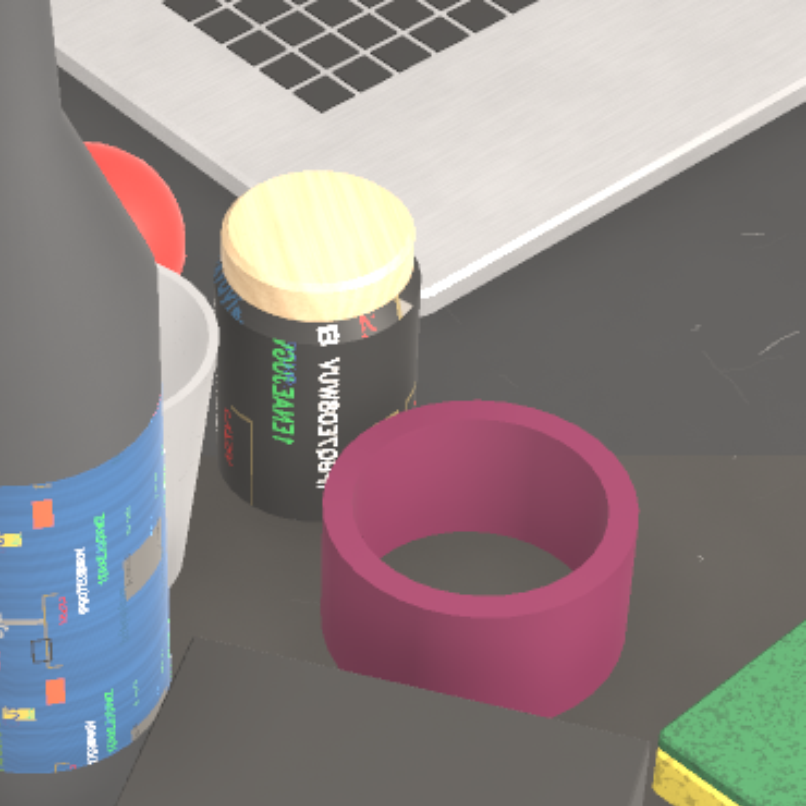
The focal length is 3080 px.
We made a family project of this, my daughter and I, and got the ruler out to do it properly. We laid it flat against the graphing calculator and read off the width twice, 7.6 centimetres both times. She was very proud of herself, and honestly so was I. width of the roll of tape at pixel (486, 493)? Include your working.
Depth ~ 90.6 cm
Edges: (322, 526), (630, 577)
Span in the image = sqrt((630 - 322)**2 + (577 - 526)**2) = 312 px
Actual span = depth * span in the image / focal length = 90.6 * 312 / 3080 = 9.2 cm
